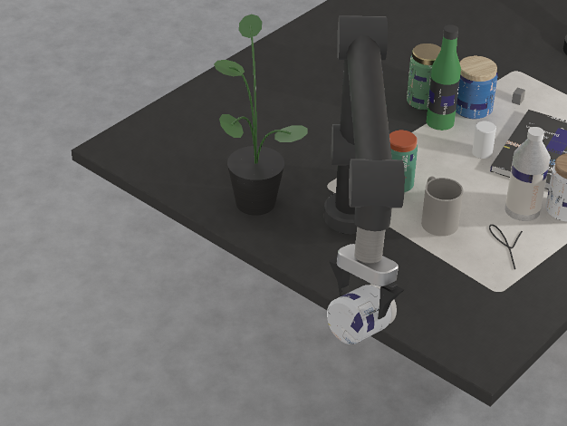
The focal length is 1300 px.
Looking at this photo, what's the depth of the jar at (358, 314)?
I'd estimate 210 centimetres.

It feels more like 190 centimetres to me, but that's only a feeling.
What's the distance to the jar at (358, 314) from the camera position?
I'd say 210 centimetres.

